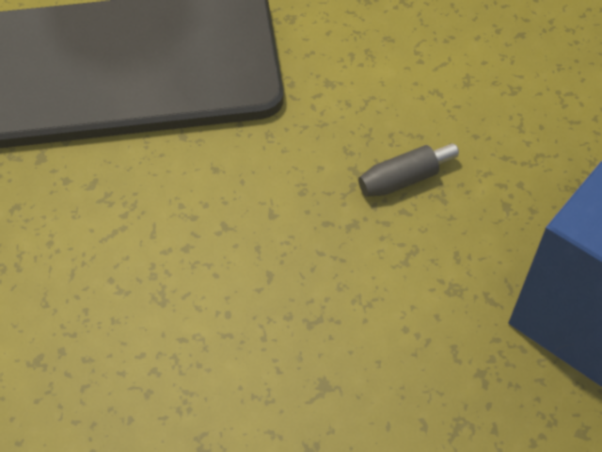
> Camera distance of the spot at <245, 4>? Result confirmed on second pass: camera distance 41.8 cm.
The camera is 41.8 cm from the spot at <245, 4>.
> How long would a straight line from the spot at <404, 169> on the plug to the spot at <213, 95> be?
I get 9.4 cm.
